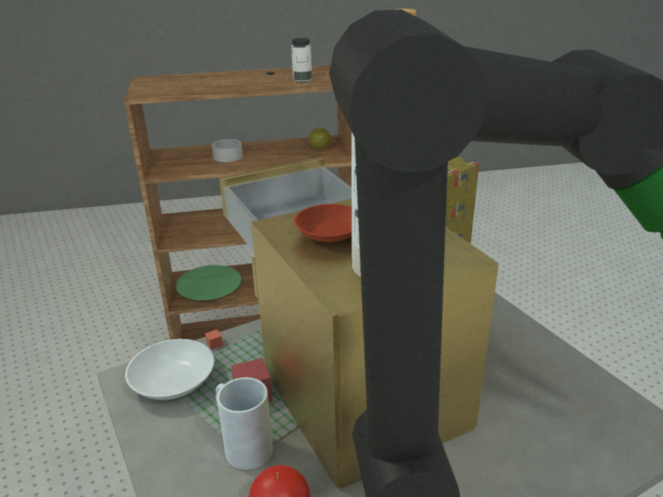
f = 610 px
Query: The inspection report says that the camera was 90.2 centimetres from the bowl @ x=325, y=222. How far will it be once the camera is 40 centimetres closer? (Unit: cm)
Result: 50.2 centimetres
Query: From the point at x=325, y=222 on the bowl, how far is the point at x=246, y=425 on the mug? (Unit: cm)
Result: 30.7 centimetres
